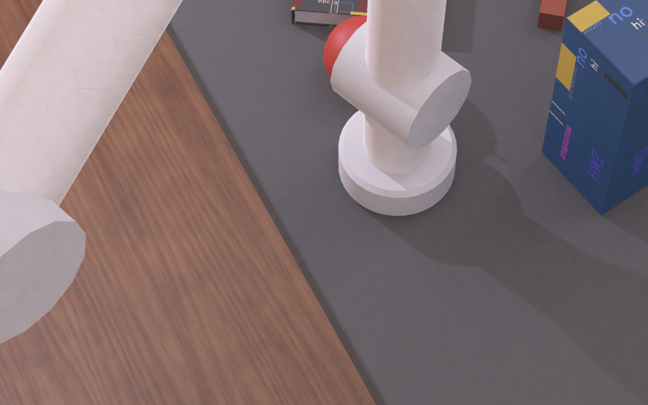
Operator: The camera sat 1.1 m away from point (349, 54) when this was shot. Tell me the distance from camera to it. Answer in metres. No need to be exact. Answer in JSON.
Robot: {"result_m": 1.1}
